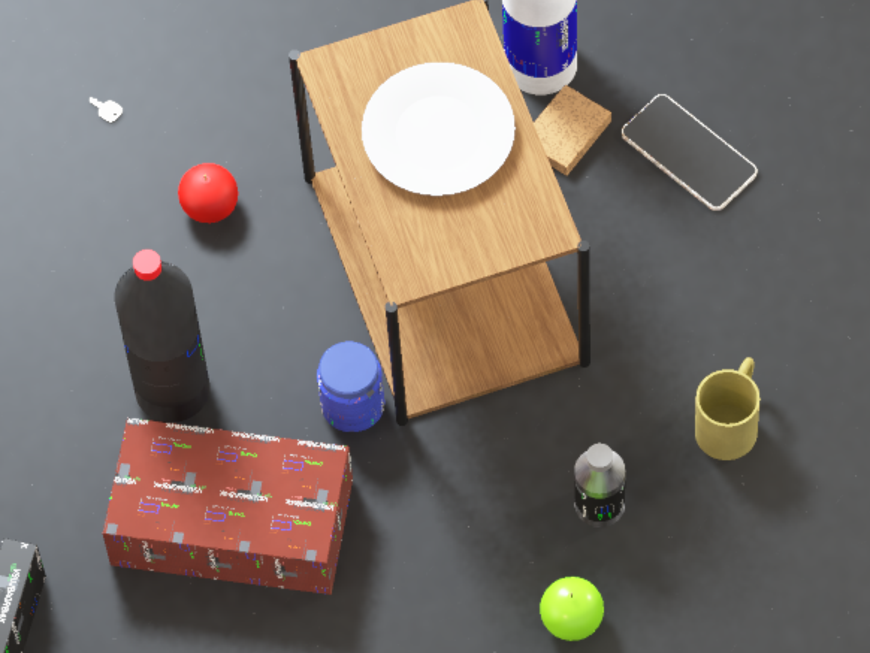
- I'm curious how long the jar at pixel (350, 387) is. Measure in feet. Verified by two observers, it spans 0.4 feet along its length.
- The span of the jar at pixel (350, 387) along its longest direction is 0.4 feet.
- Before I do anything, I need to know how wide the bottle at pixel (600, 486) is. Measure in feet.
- The span of the bottle at pixel (600, 486) from edge to edge is 0.2 feet.
